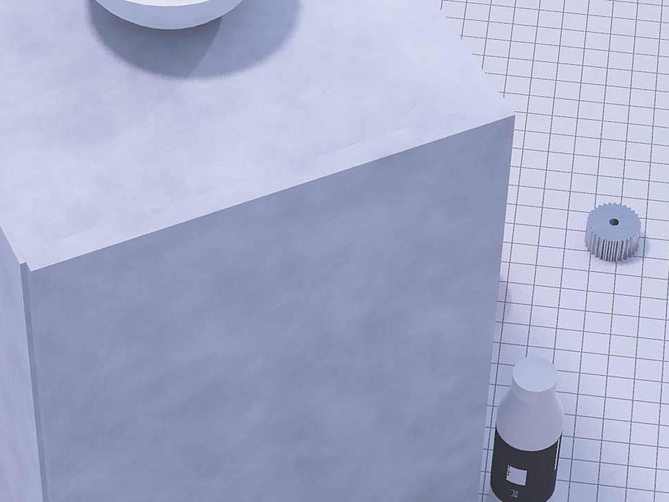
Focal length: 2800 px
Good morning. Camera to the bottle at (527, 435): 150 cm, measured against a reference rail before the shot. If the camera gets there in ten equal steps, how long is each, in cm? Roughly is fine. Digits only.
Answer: 15
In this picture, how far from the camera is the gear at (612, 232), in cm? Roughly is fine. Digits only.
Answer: 168
